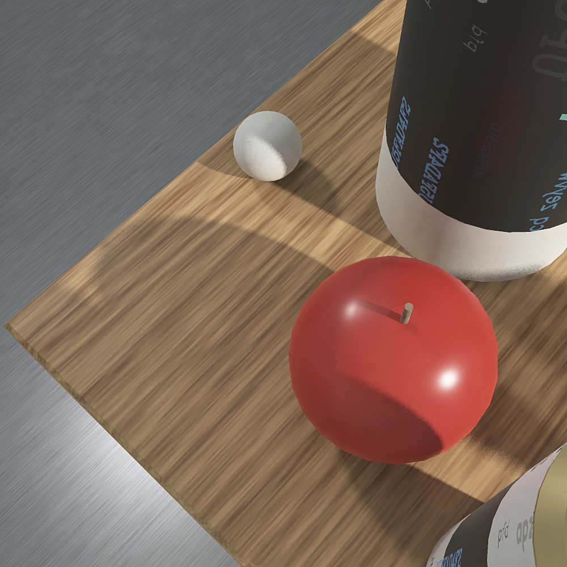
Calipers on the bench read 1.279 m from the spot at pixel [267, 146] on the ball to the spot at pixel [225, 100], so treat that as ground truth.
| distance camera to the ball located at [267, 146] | 0.297 m |
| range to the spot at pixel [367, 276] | 0.233 m |
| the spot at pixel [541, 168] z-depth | 0.227 m |
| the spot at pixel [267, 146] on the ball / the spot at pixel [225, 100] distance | 1.279 m |
